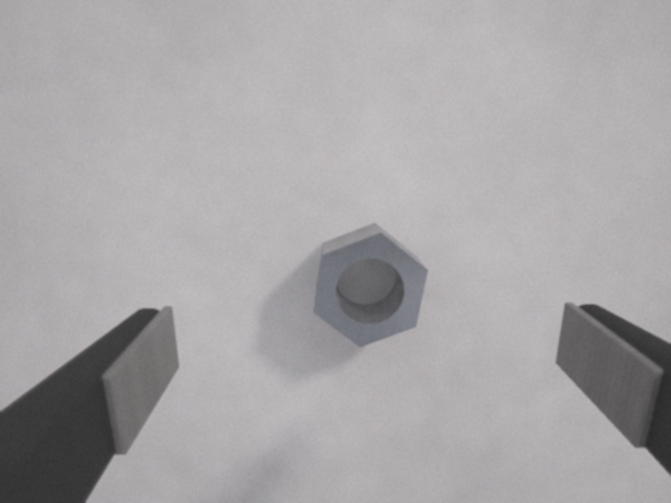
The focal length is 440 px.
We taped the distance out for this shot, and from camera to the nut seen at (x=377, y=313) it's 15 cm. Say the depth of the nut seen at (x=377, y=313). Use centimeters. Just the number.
15
